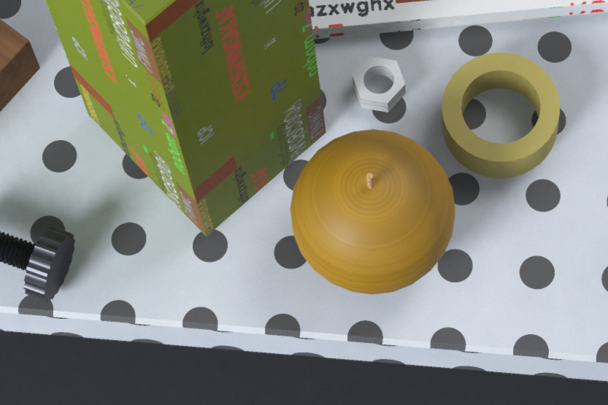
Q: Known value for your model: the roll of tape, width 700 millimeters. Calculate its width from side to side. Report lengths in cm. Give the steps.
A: 700 millimeters can't be right, so I'll go by the picture.
Distance from the camera ~ 96.7 cm
Edge pixels: (442, 115), (559, 115)
Size in pixels = 559 - 442 = 117 px
Focal length ~ 2400 px
Real size = distance from the camera * size in pixels / focal length = 96.7 * 117 / 2400 = 4.7 cm
